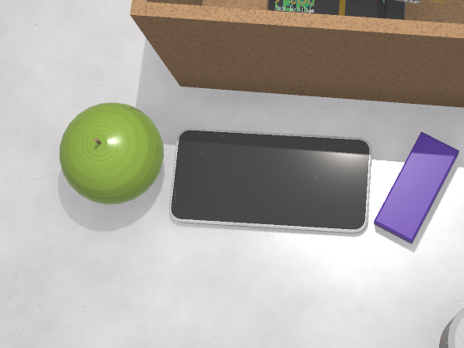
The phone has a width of 74 mm.
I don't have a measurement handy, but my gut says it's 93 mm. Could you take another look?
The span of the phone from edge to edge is 74 mm.
